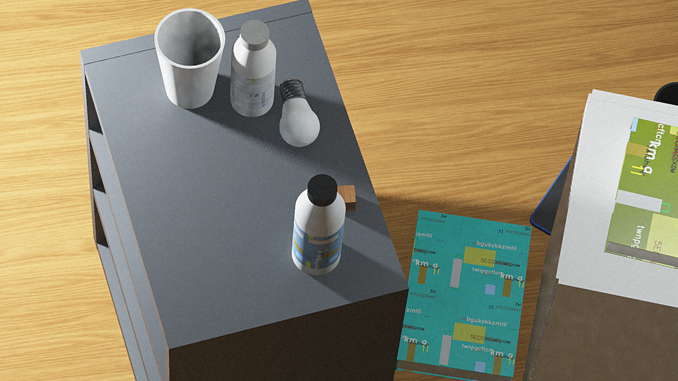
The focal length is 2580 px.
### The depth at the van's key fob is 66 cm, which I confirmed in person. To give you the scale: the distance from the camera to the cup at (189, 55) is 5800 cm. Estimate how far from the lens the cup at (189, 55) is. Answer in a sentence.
About 276 cm, going by the photo. Is 5800 cm a typo?

